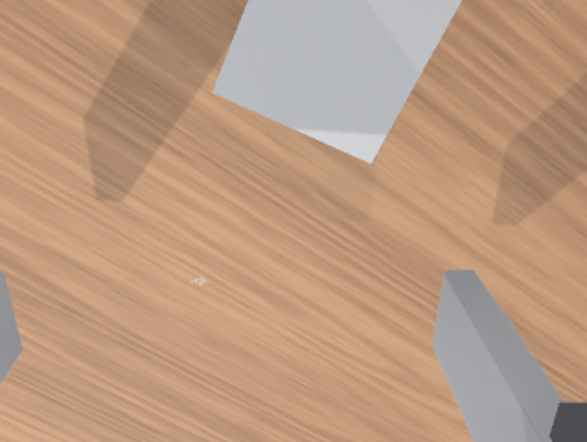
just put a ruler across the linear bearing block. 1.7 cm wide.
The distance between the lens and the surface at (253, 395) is 15.5 cm.
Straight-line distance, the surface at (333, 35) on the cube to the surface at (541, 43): 5.5 cm.
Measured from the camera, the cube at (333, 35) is 8.2 cm away.
